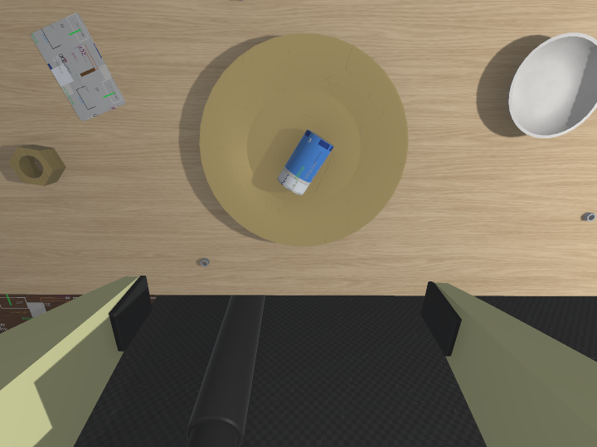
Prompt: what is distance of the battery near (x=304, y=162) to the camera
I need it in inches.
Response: about 12.2 in

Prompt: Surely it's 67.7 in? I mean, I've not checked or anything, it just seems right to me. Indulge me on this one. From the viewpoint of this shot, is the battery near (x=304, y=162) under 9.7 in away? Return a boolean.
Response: false

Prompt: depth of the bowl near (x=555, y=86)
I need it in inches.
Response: about 12.4 in

